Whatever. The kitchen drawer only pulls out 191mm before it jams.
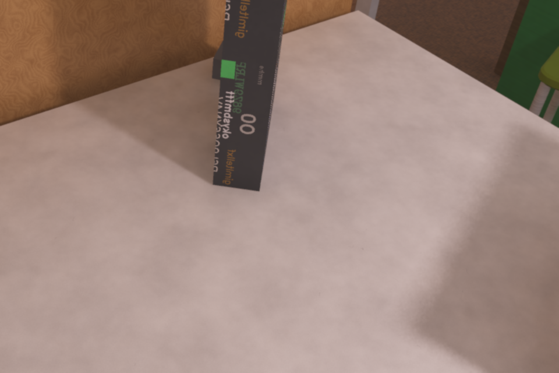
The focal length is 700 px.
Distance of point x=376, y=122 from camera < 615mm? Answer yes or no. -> no
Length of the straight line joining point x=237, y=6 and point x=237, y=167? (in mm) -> 187mm
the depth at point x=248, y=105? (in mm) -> 705mm
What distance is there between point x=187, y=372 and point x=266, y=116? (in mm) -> 266mm
